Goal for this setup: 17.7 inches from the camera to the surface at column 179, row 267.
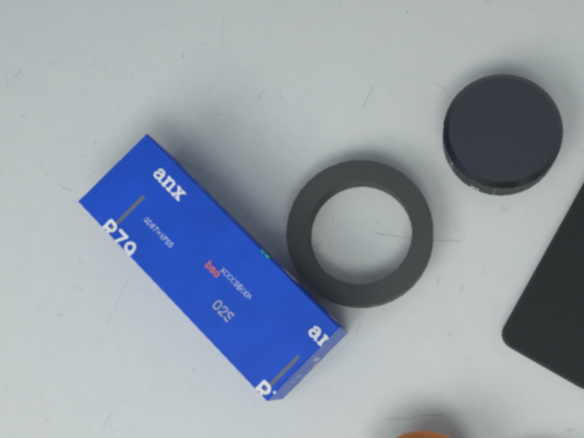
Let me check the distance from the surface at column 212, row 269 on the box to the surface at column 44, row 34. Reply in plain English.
Roughly 10.6 inches.

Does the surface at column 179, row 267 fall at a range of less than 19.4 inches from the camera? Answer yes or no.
no

